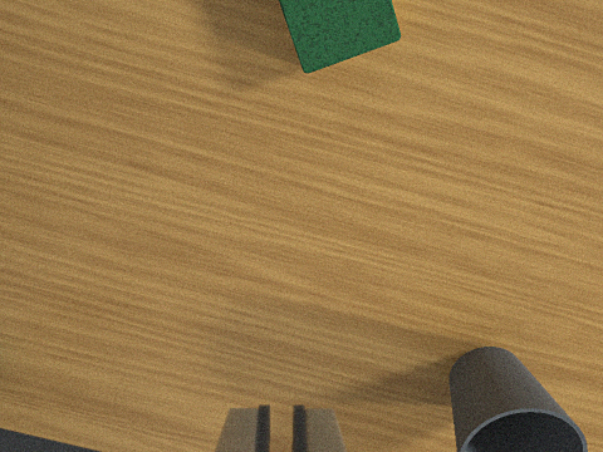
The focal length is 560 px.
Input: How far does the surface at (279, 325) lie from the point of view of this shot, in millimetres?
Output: Somewhere near 457 mm.
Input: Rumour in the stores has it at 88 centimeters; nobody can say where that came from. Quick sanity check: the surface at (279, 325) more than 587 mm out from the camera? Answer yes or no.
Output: No
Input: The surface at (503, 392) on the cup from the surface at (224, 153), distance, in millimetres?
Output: I'd say 259 mm.
